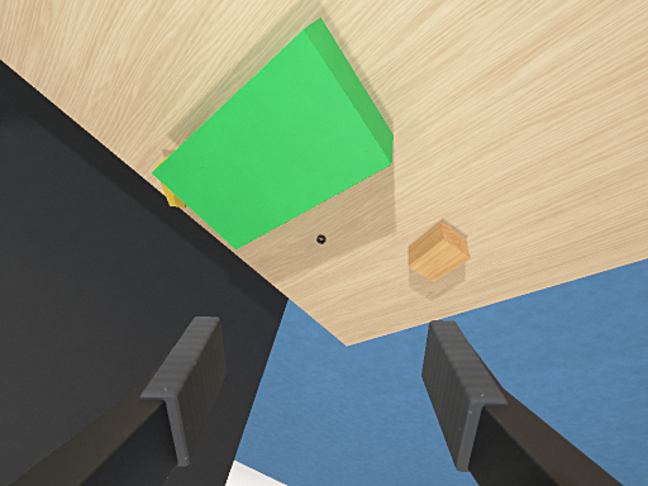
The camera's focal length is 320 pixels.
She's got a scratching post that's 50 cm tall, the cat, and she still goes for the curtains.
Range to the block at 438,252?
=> ~42.4 cm
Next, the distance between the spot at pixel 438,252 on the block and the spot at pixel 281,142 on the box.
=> ~24.6 cm
